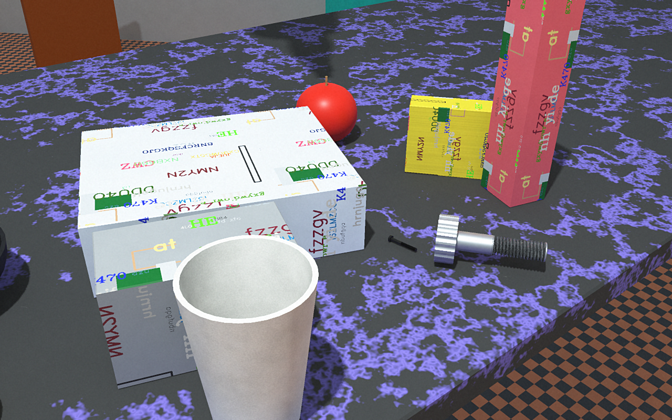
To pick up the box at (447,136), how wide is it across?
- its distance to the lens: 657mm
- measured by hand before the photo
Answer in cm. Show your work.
Distance from the camera ≈ 65.7 cm (given)
Edges: (407, 133), (486, 140)
Span in the image = √((486 − 407)² + (140 − 133)²) = 79 px
Focal length ≈ 630 px
True span = distance from the camera × span in the image / focal length = 65.7 × 79 / 630 = 8.2 cm
